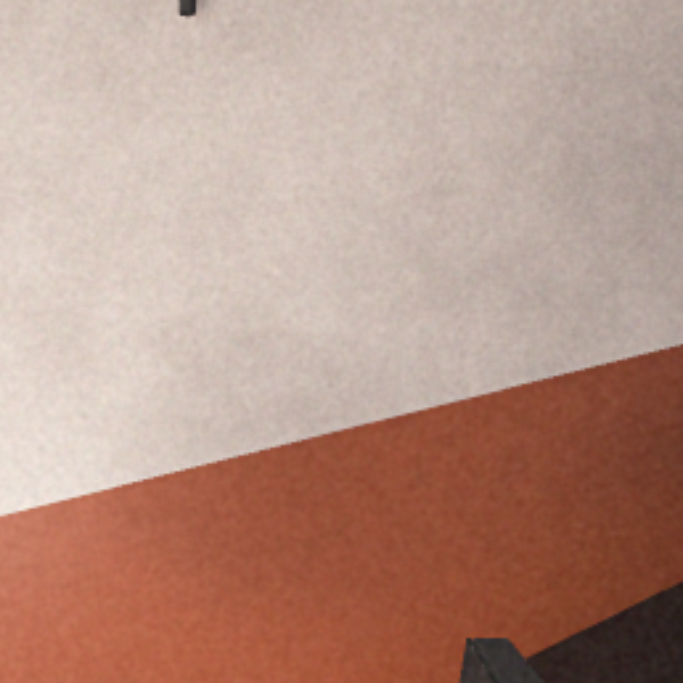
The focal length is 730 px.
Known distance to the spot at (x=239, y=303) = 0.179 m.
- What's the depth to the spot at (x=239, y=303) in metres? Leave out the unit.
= 0.179
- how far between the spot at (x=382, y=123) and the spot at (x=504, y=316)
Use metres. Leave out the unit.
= 0.053
